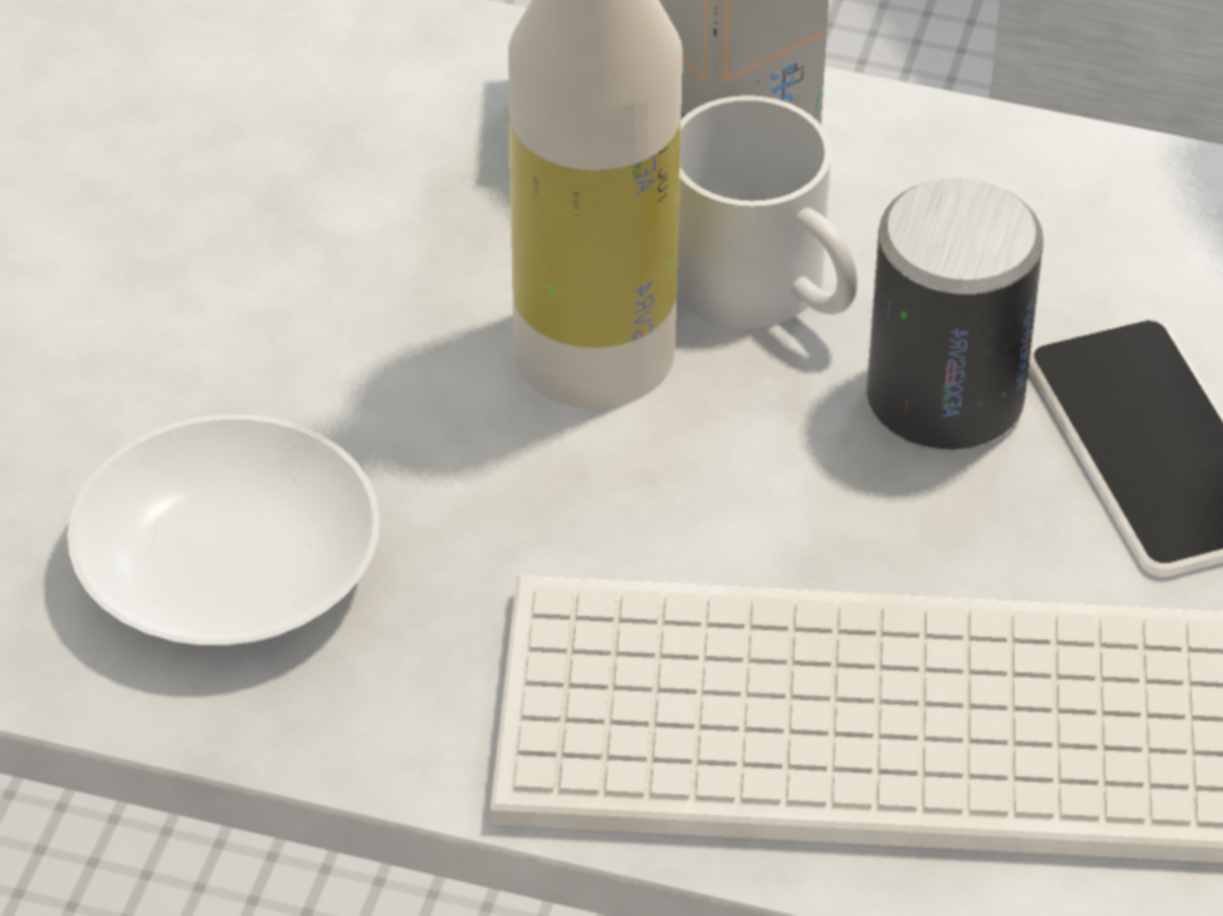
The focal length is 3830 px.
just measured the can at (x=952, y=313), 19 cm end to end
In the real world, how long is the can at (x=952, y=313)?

From what you told me, 19 cm.

